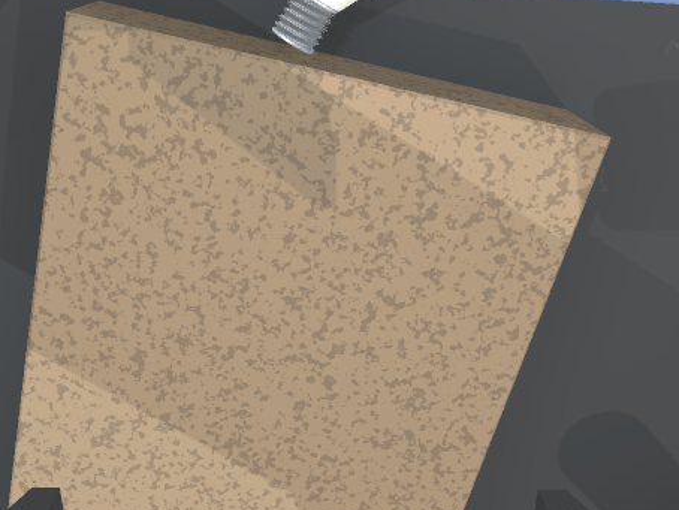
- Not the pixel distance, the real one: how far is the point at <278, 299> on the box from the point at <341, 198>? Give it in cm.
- 3.1 cm
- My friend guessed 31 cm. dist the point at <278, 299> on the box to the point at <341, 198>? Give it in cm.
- 3.1 cm
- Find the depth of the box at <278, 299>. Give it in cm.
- 18.2 cm
